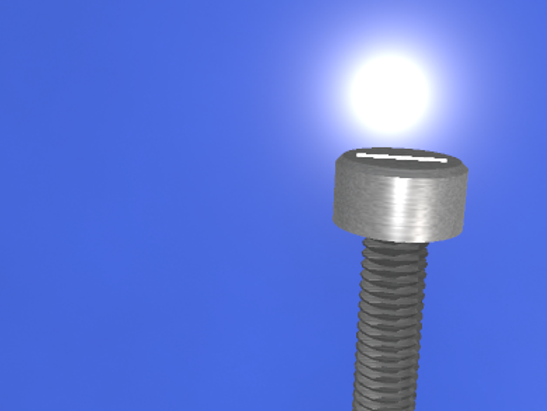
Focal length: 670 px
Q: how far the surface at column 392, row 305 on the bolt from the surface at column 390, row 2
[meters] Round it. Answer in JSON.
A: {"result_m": 0.09}
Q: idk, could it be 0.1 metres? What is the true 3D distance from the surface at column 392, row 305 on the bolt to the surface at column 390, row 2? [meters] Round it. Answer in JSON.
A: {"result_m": 0.09}
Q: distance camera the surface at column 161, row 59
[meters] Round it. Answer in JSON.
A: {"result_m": 0.21}
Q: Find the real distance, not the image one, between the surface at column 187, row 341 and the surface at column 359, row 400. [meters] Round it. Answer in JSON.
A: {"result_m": 0.07}
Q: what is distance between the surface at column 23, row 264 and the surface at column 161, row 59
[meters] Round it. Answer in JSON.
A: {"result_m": 0.09}
